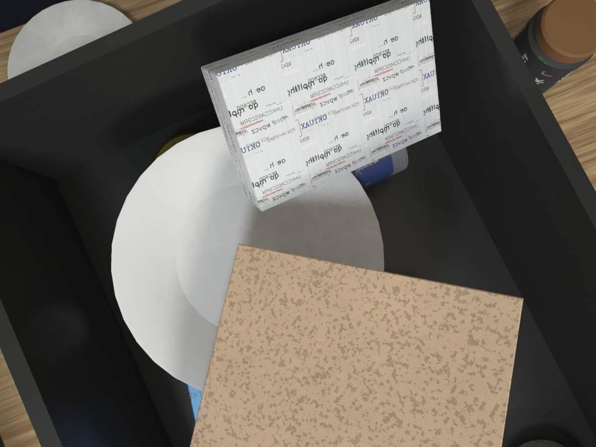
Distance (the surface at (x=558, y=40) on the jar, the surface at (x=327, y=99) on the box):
22.1 cm
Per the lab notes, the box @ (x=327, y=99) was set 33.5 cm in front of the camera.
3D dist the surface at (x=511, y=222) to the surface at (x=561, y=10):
18.4 cm
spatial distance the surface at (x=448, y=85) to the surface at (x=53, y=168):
38 cm
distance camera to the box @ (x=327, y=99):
33.5 cm
